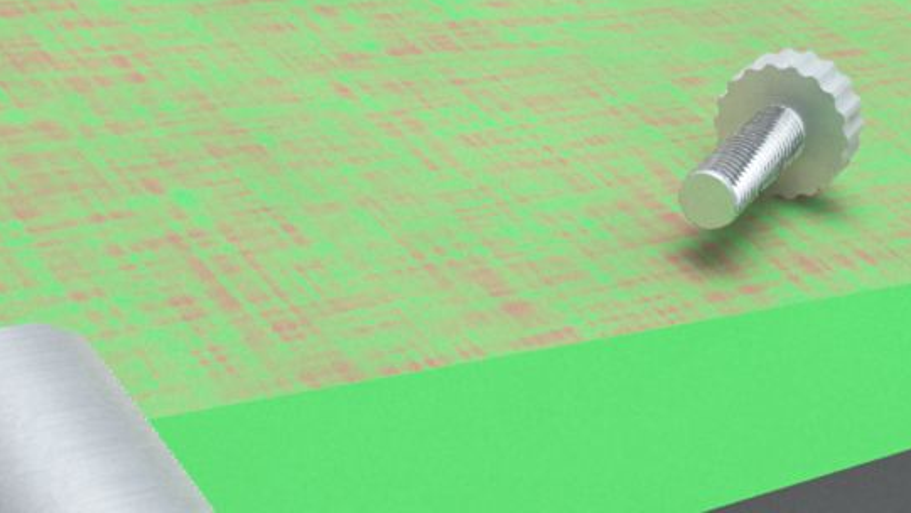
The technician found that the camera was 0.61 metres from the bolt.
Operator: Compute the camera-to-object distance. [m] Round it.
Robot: 0.61 metres
